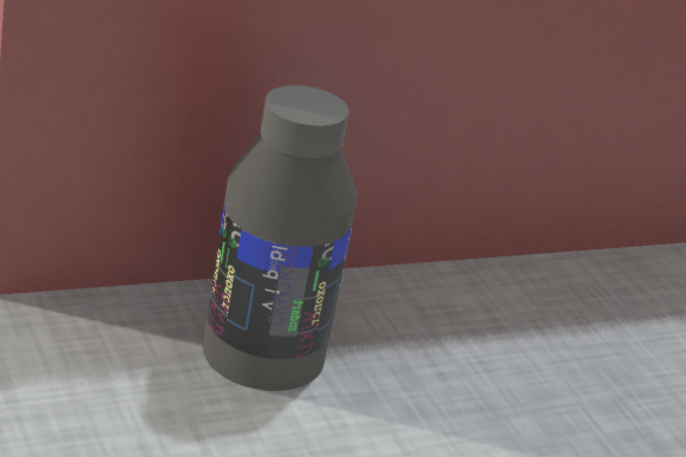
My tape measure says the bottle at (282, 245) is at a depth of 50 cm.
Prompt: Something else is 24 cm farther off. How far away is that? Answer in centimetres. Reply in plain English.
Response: That comes to 74 cm.

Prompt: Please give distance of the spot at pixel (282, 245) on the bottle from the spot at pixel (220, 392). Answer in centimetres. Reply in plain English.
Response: 5.9 cm

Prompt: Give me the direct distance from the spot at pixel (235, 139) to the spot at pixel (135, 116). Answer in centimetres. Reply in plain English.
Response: Straight line: 3.9 cm.

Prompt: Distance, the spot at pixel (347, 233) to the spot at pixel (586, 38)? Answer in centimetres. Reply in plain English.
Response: It comes to 13.4 cm.

